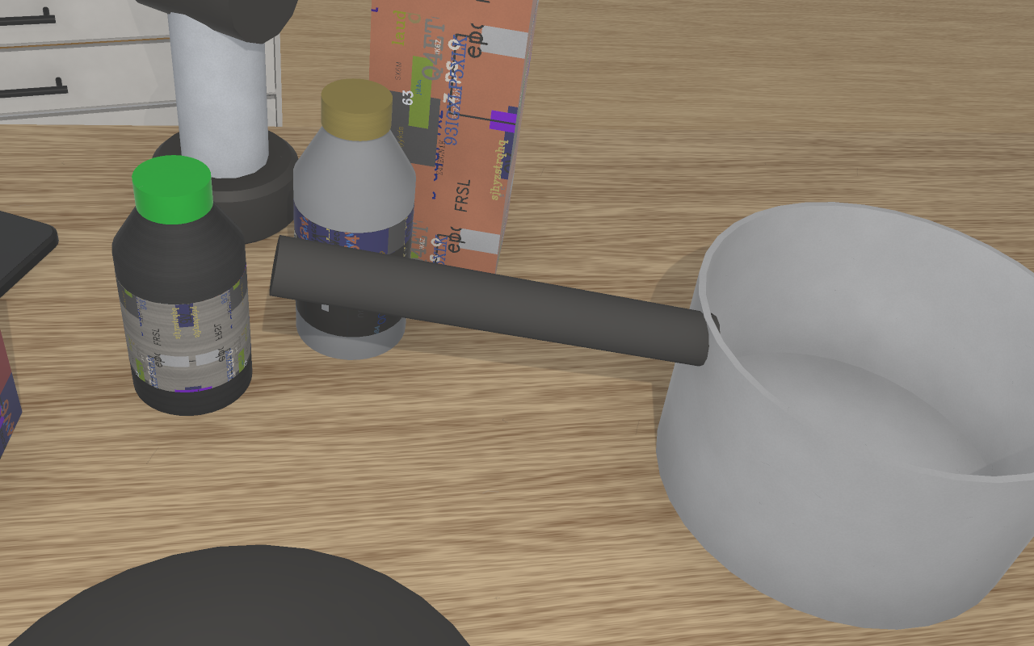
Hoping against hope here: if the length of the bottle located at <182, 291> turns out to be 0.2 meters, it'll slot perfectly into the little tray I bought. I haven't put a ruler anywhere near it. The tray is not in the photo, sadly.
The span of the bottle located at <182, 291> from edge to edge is 0.05 meters.
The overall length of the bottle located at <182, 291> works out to 0.12 meters.
